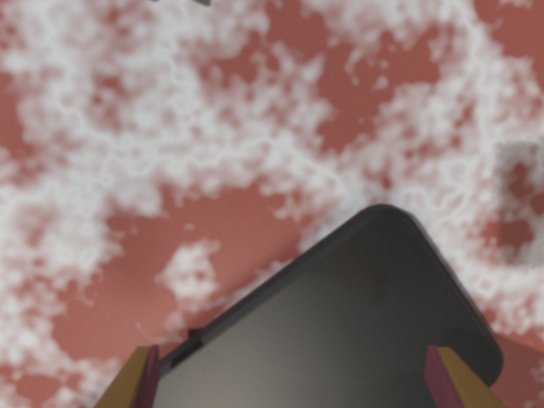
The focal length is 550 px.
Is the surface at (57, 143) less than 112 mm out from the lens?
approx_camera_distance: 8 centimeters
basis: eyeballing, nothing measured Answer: nope
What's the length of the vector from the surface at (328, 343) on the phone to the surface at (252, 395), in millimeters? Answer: 27
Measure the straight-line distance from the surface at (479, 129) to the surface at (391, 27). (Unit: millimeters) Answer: 40
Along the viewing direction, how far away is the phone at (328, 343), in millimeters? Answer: 161
